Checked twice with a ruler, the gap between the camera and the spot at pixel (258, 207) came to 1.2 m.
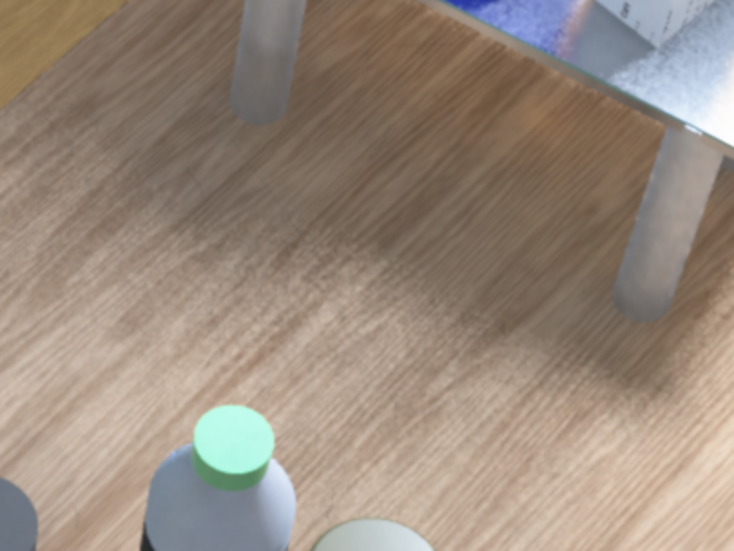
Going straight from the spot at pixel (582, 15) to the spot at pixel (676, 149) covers 0.05 m.
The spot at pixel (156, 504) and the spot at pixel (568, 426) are 0.18 m apart.
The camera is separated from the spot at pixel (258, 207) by 1.2 m.
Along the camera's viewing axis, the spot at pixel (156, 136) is 1.21 m out.
